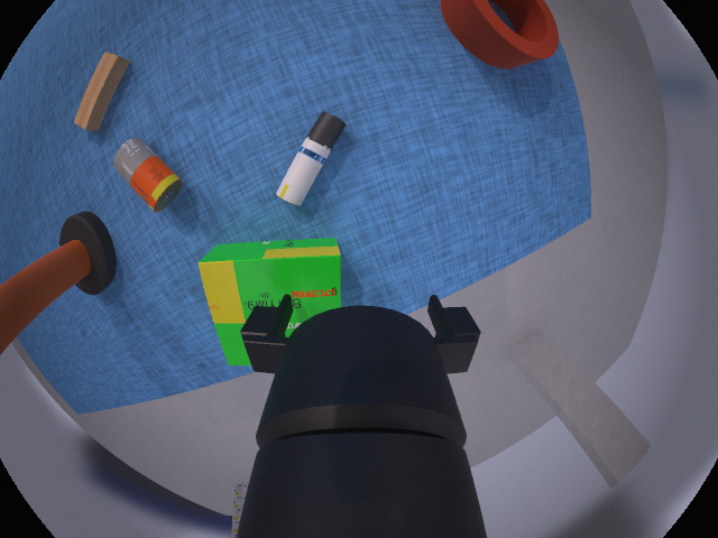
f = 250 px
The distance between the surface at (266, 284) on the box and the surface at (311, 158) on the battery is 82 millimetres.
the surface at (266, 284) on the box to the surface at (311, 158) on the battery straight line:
82 millimetres.
